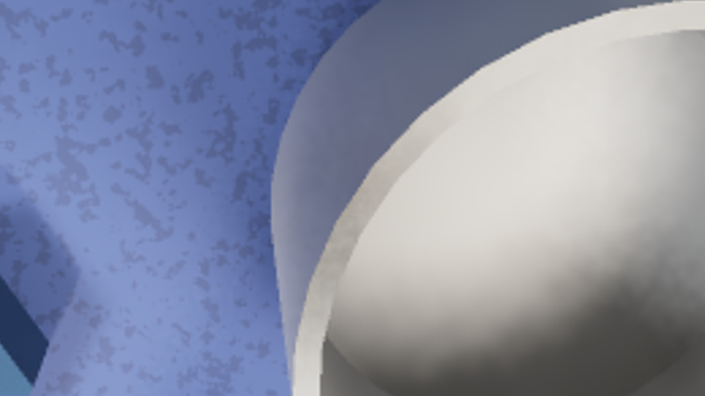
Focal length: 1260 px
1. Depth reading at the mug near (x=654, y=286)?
22.1 cm
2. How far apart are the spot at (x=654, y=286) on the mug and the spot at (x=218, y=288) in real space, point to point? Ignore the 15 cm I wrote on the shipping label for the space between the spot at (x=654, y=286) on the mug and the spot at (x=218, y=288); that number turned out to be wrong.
7.5 cm
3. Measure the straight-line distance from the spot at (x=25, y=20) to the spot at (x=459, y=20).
7.9 cm
